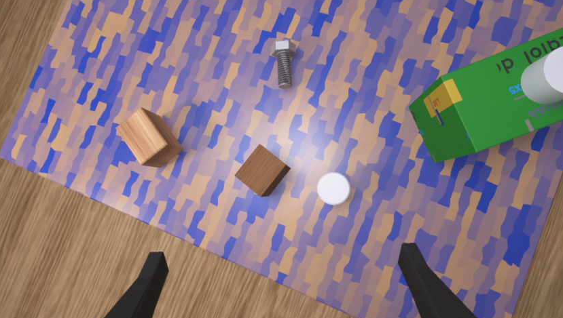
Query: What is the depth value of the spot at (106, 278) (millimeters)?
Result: 1144 millimetres
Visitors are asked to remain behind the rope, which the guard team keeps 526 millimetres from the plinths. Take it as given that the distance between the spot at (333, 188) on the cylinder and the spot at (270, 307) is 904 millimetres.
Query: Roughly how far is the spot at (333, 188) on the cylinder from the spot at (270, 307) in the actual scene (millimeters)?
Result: 904 millimetres
